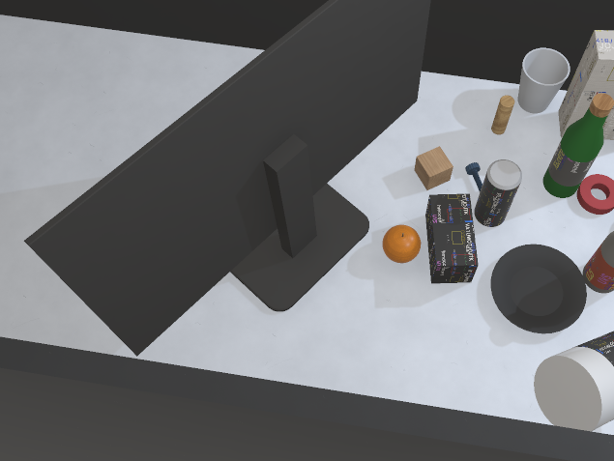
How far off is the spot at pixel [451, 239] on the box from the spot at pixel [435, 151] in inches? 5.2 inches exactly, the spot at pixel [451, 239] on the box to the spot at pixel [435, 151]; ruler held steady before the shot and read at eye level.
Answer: From what you told me, 5.2 inches.
